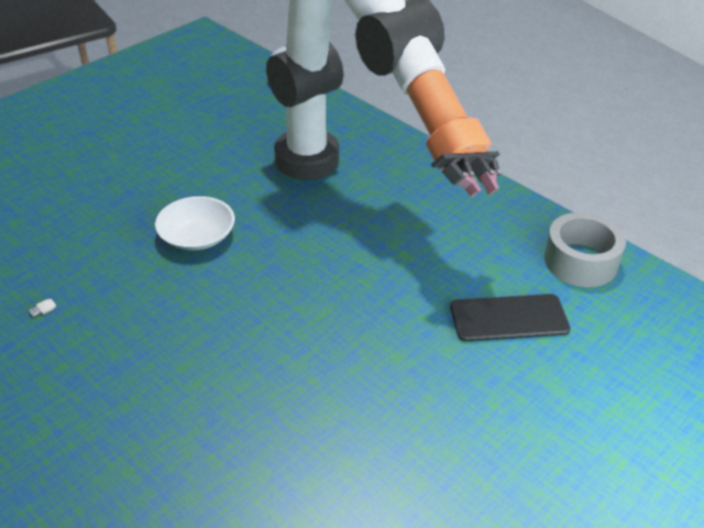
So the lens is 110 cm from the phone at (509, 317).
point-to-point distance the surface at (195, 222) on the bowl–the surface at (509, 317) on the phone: 48 cm
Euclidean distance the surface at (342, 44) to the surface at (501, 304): 259 cm
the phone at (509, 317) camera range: 110 cm
